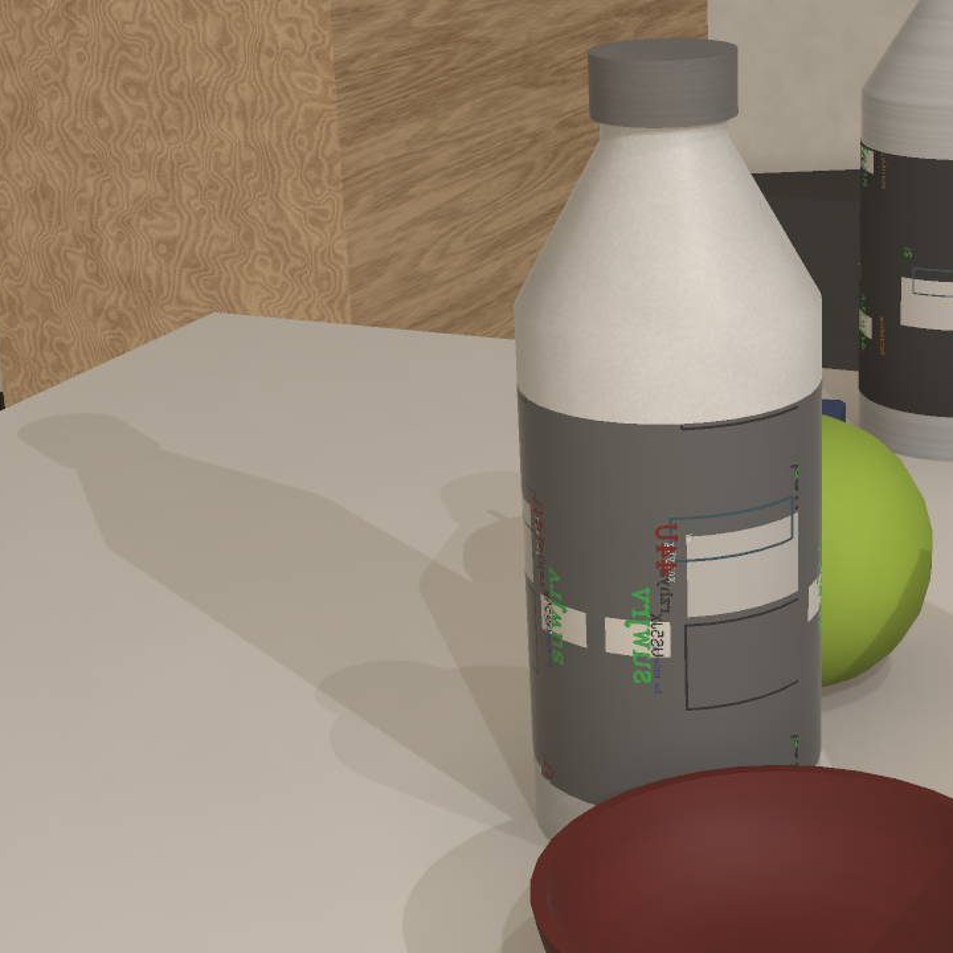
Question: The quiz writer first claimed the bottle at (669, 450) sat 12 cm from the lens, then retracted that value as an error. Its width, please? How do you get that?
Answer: Depth ≈ 45.8 cm
Edge pixels: (520, 442), (821, 431)
Apparent size = √((821 - 520)² + (442 - 431)²) = 301 px
Focal length ≈ 2220 px
True size = depth × apparent size / focal length = 45.8 × 301 / 2220 = 6.2 cm
